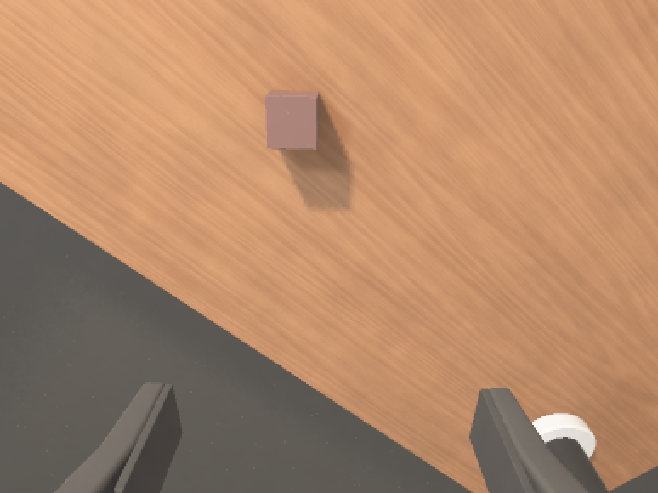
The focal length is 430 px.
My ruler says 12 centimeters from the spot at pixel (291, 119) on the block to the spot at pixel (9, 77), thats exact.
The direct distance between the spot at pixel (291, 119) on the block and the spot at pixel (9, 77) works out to 12 centimeters.
